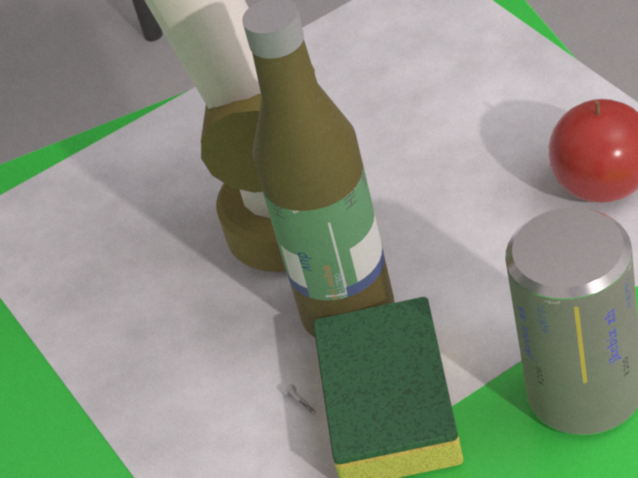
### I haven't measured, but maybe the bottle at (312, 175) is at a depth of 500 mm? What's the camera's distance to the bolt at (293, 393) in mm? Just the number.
986

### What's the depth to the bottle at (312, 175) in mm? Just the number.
916

